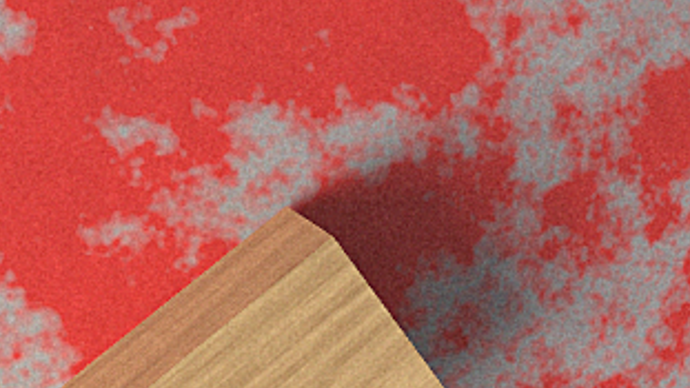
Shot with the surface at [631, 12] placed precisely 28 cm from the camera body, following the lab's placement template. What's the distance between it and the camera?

28 cm

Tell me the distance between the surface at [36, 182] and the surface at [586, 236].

around 13 cm

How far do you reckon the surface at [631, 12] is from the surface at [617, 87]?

around 1.8 cm

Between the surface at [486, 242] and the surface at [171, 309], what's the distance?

around 7.6 cm

